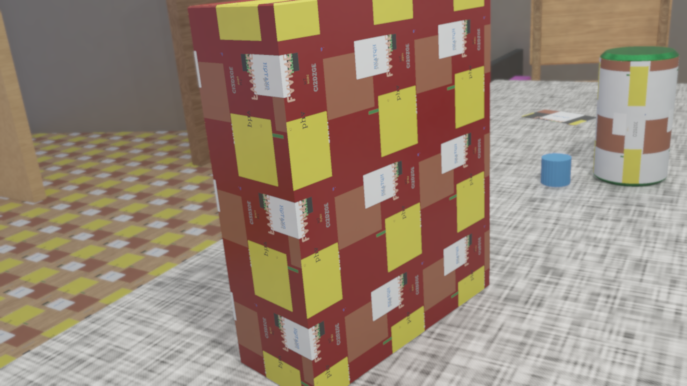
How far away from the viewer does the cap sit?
approximately 60.2cm
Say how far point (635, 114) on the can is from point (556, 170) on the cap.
approximately 8.4cm
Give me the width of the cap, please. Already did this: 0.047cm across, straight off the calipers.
About 2.7cm, going by the photo. Is 0.047cm a typo?
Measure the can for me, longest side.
approximately 12.8cm
